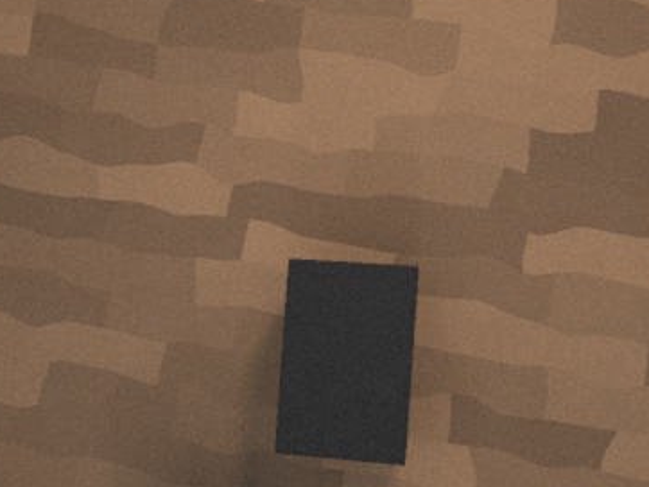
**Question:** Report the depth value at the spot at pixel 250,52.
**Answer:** 0.271 m

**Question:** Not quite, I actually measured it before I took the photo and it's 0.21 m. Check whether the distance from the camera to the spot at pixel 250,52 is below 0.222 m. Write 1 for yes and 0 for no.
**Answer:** 1

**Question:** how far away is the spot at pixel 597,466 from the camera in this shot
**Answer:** 0.176 m

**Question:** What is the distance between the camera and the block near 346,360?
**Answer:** 0.166 m

